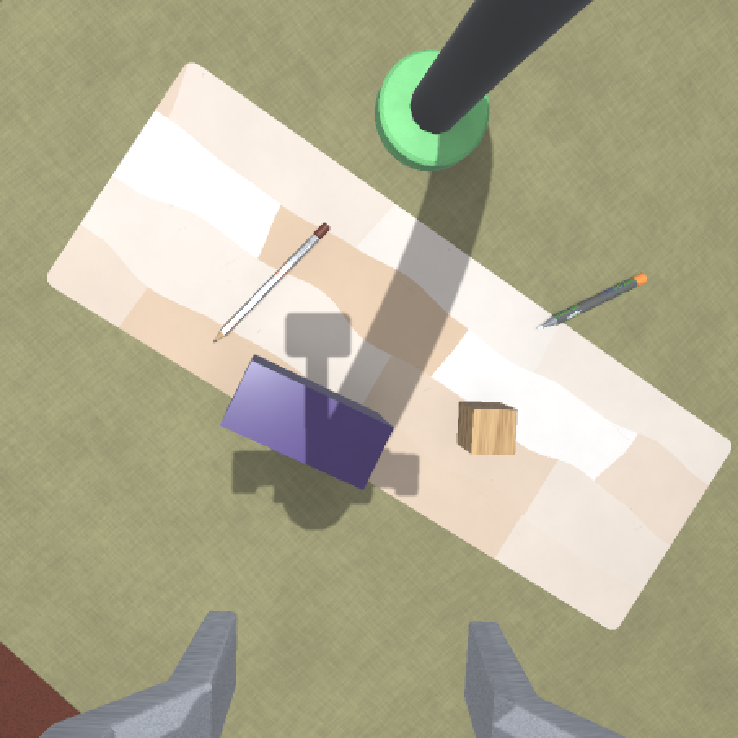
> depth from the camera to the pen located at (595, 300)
0.51 m
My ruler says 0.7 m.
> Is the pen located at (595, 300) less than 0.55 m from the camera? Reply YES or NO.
NO
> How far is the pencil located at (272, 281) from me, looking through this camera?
0.64 m
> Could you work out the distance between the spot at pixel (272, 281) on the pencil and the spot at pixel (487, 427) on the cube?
0.29 m
